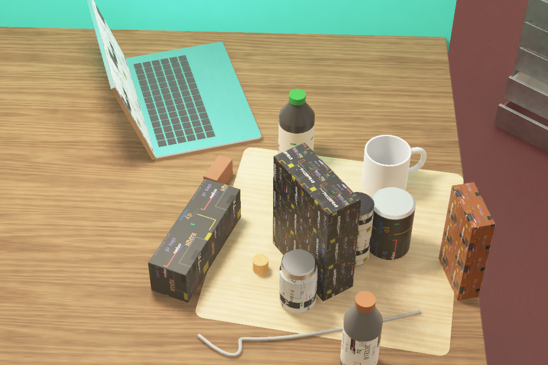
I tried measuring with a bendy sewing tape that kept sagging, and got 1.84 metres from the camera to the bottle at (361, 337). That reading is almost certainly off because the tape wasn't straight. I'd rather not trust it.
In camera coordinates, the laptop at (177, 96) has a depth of 2.04 metres.
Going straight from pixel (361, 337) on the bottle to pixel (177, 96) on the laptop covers 0.74 metres.
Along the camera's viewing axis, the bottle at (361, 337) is 1.51 metres out.
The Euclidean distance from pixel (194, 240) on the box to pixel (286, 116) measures 0.3 metres.
